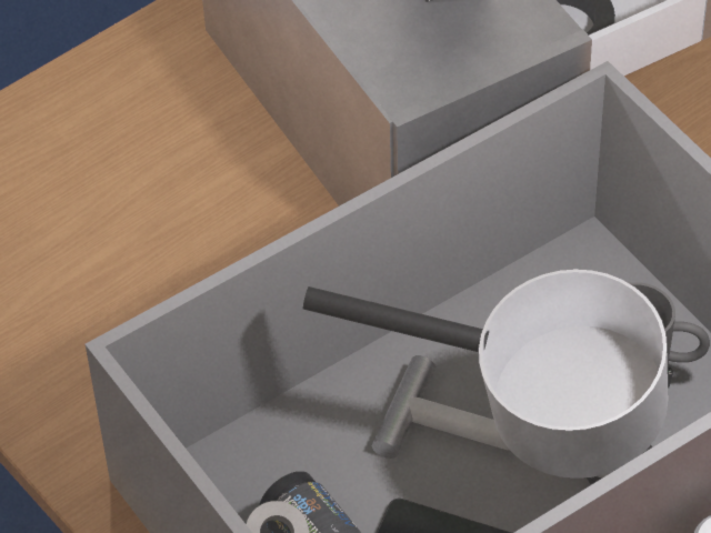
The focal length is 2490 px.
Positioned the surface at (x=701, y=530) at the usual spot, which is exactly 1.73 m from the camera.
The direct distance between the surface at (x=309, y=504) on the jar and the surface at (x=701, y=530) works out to 0.28 m.
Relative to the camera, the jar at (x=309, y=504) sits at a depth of 1.8 m.
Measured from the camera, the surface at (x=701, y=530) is 1.73 m away.
